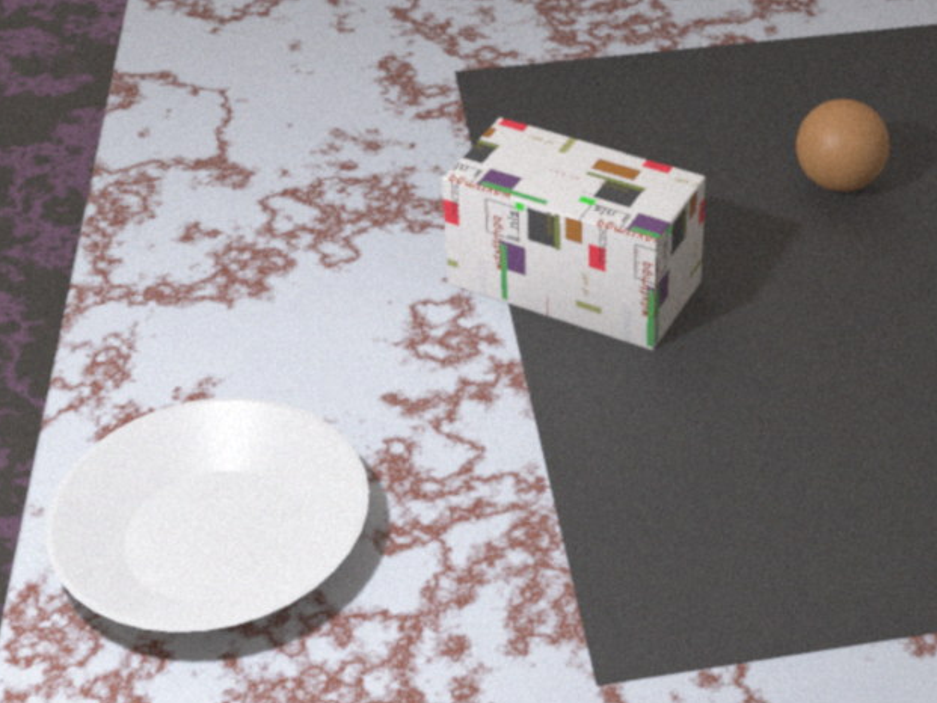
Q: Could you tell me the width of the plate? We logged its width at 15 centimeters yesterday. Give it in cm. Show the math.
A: Actual size: about 15.0 cm (your figure)
So the width is 15.0 cm.
